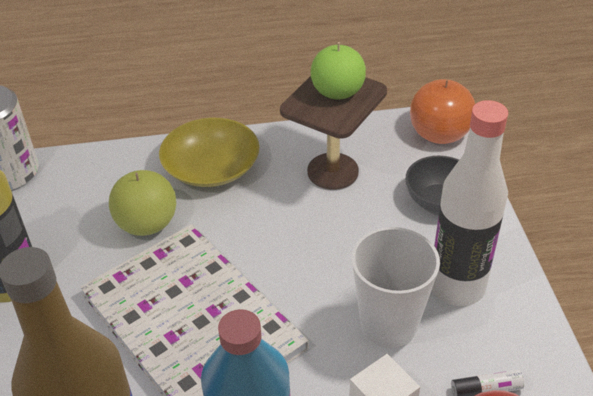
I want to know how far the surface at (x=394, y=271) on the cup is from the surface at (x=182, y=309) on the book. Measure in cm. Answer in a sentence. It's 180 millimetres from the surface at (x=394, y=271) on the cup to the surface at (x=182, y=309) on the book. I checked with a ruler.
The 3D distance between the surface at (x=394, y=271) on the cup and the surface at (x=182, y=309) on the book comes to 18 cm.

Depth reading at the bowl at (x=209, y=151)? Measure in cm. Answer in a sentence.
The bowl at (x=209, y=151) has a depth from the camera of 82.7 cm.

